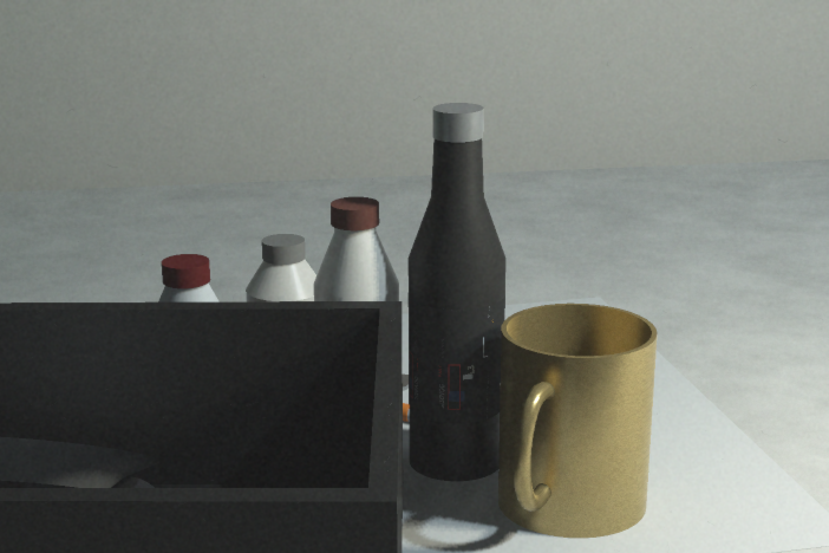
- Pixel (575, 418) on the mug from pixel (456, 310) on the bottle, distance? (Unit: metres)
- about 0.105 meters
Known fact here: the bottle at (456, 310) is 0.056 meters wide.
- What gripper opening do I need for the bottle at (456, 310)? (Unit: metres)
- 0.056 meters
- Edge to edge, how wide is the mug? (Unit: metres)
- about 0.084 meters
